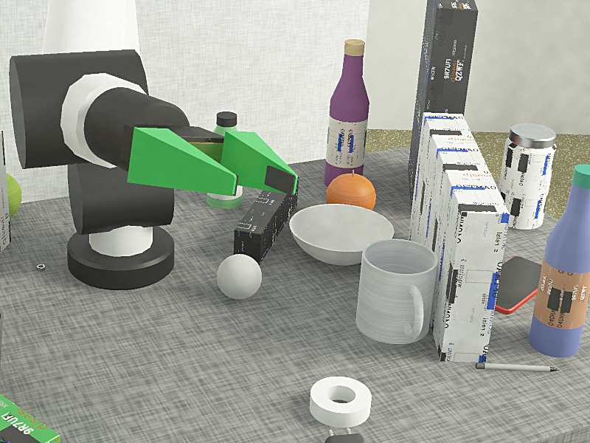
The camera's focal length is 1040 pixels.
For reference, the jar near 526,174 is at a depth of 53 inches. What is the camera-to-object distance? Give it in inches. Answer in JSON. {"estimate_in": 53}
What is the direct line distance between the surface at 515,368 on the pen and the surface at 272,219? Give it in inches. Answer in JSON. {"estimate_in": 14.3}
